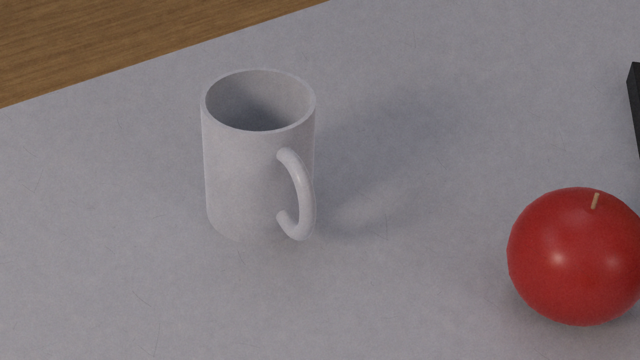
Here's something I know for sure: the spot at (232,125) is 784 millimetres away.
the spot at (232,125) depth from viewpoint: 784 millimetres
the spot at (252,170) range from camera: 712 millimetres
